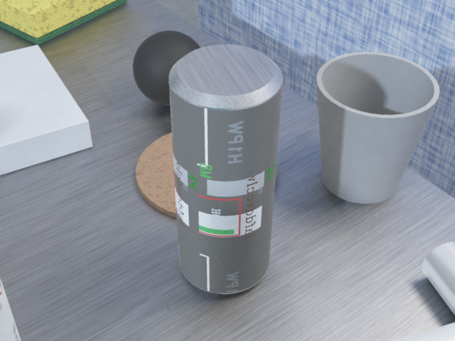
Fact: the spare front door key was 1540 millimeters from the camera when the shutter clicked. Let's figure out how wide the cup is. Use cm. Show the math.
Depth: about 40.0 cm
Edges: (317, 103), (415, 147)
Size in the image = sqrt((415 - 317)^2 + (147 - 103)^2) = 107 px
Focal length: about 650 px
True size = depth * size in the image / focal length = 40.0 * 107 / 650 = 6.6 cm
